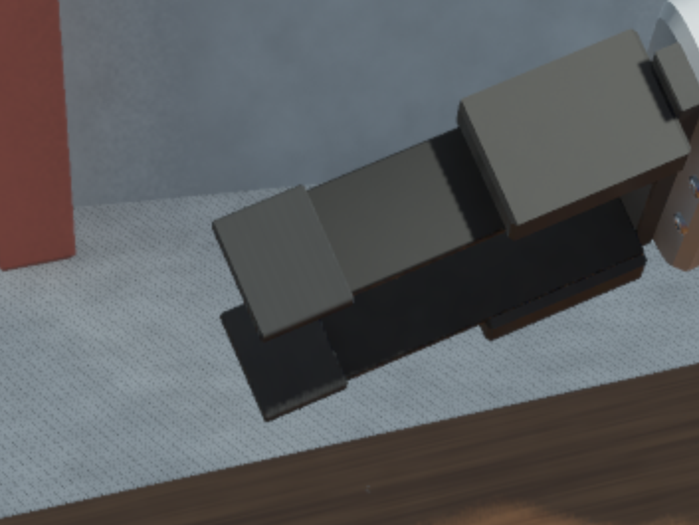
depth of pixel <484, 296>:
88.7 cm
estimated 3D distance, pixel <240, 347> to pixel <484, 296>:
5.7 cm
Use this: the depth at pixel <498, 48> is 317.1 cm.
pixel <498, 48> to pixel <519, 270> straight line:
235.2 cm
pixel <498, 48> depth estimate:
317.1 cm
